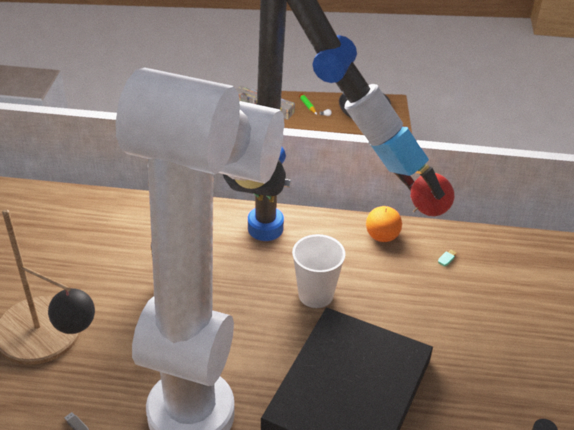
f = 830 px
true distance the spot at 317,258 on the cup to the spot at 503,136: 1920mm.
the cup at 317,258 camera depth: 1443mm.
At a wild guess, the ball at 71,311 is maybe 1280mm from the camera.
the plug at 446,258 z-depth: 1517mm.
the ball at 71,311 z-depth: 1178mm.
